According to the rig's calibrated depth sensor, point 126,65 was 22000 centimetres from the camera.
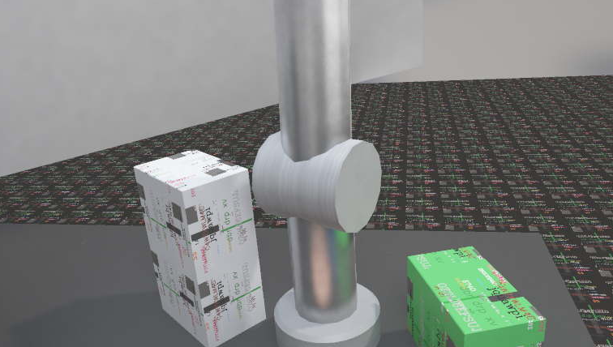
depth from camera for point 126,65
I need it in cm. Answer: It looks closer to 340.5 centimetres, so I'd double-check that 22000 centimetres.
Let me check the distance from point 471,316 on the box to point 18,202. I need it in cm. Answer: 275.9 centimetres
